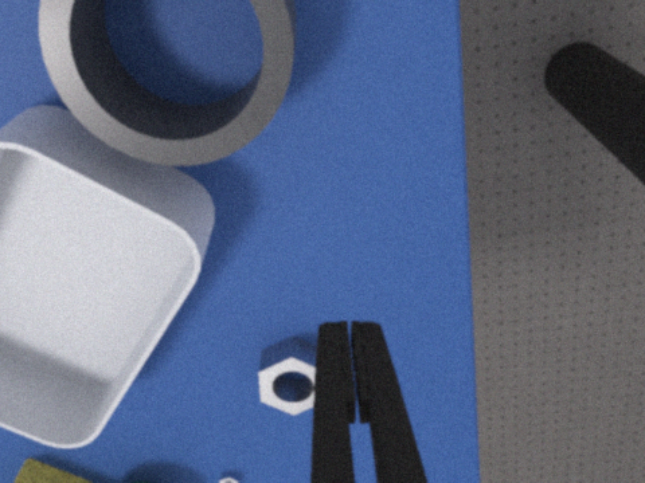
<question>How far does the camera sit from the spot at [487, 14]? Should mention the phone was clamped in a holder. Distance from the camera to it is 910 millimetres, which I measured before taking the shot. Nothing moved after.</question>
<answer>That's 910 millimetres.</answer>
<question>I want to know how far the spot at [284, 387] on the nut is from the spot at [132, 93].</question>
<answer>It comes to 194 millimetres.</answer>
